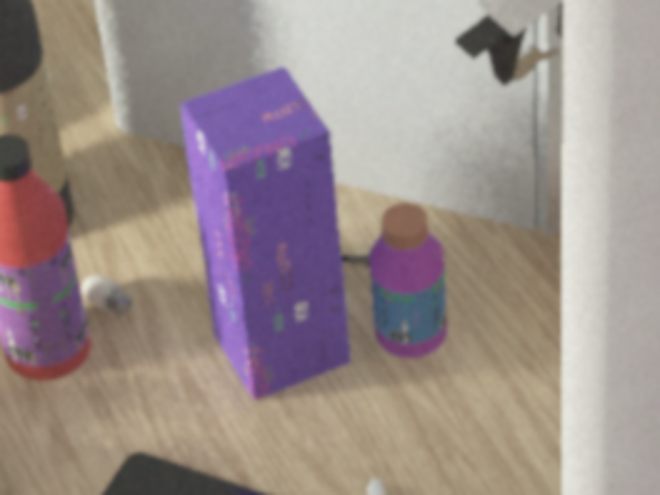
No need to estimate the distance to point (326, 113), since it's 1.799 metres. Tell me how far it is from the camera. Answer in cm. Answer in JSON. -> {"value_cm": 179.9}
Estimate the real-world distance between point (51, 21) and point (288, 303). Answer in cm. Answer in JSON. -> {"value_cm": 42.4}
